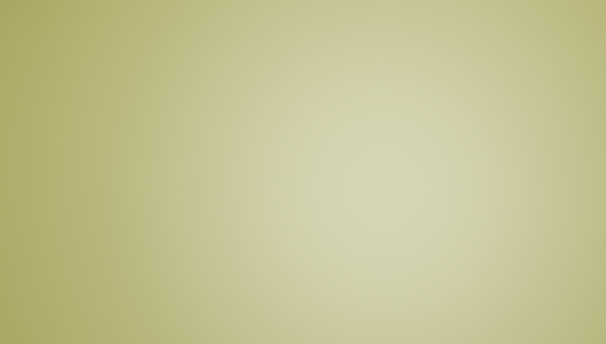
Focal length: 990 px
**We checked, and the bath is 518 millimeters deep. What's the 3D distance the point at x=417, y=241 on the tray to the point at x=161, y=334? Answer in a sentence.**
The Euclidean distance from the point at x=417, y=241 on the tray to the point at x=161, y=334 measures 58 millimeters.

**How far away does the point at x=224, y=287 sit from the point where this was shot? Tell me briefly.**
The point at x=224, y=287 is at a depth of 214 millimeters.

